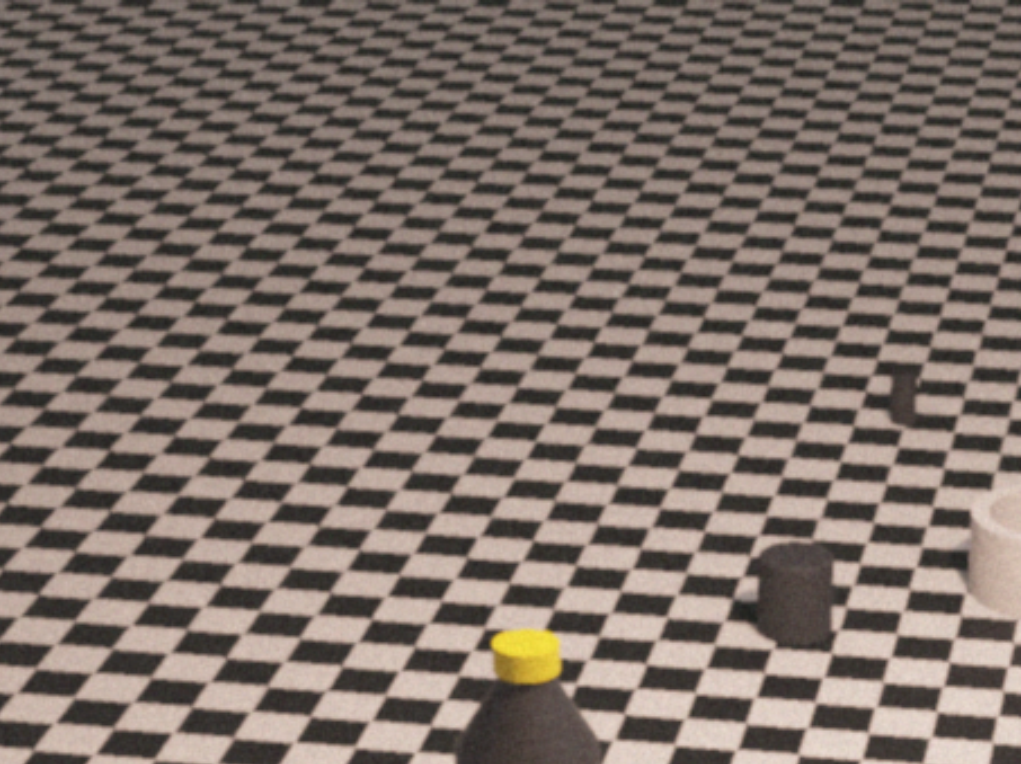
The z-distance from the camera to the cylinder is 1.99m.
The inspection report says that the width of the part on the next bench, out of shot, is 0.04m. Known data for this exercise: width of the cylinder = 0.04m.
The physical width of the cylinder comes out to 0.04m.
